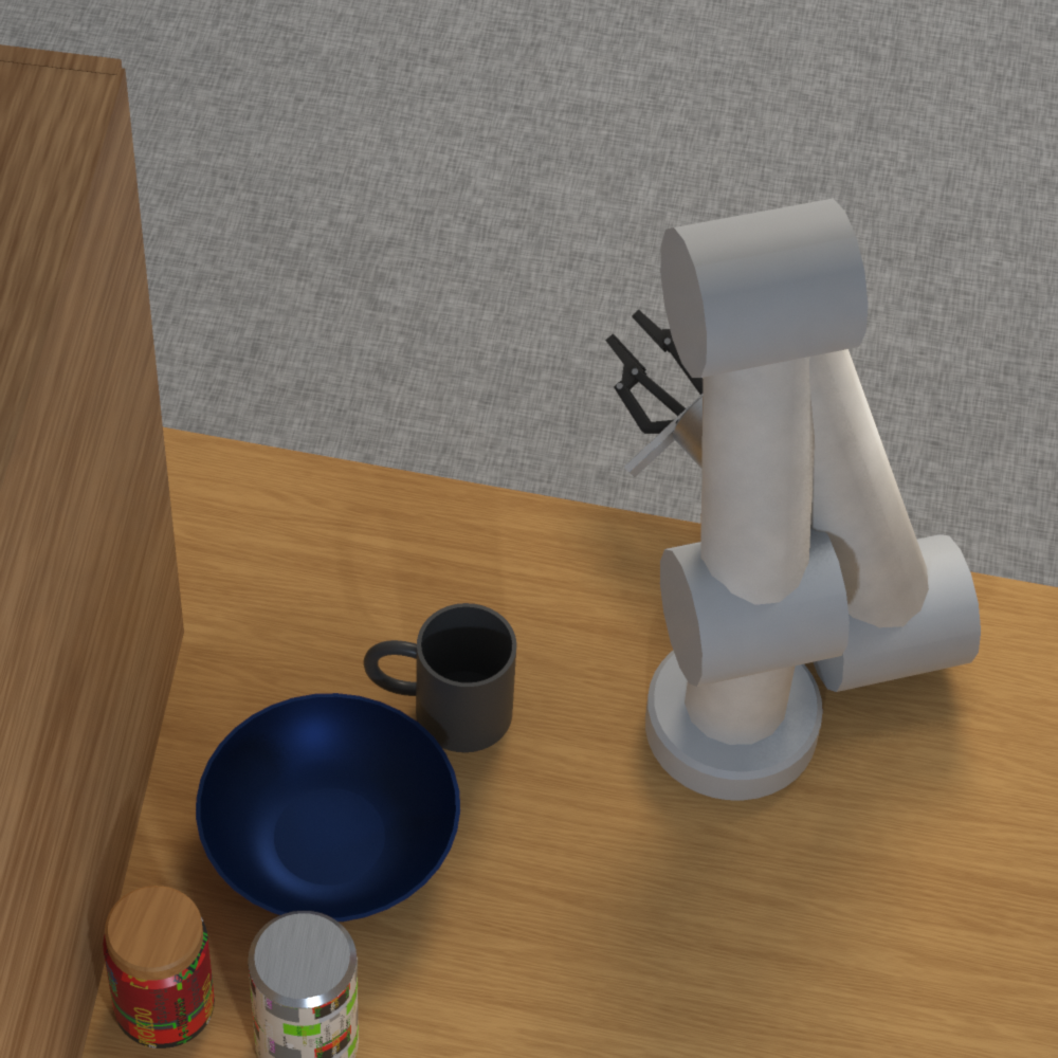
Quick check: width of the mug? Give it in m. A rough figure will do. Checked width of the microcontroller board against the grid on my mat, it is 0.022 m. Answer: around 0.1 m
